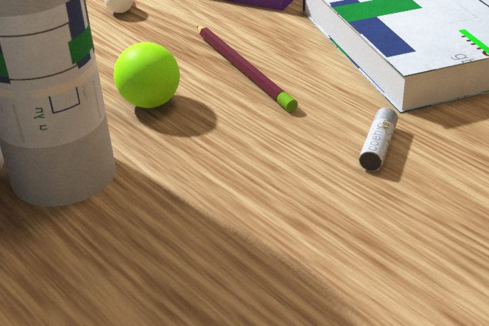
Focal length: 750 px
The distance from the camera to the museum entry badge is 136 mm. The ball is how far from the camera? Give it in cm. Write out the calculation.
Actual size ≈ 4.2 cm
Edge pixels: (113, 75), (179, 75)
Size in the image = 179 - 113 = 66 px
Depth = focal length × actual size / size in the image = 750 × 4.2 / 66 = 47.7 cm
